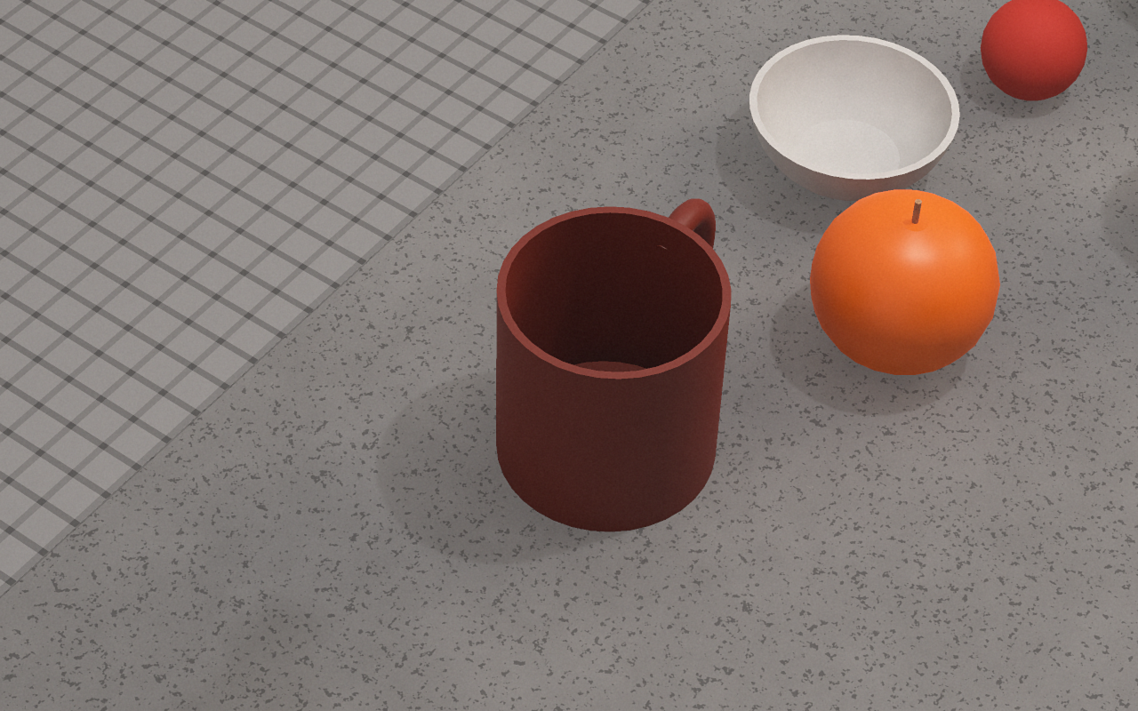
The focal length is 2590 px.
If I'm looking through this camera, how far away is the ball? ~103.4 cm
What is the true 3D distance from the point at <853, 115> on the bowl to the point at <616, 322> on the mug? ~16.7 cm
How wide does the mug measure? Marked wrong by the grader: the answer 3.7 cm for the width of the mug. ~7.7 cm
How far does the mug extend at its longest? ~11.3 cm
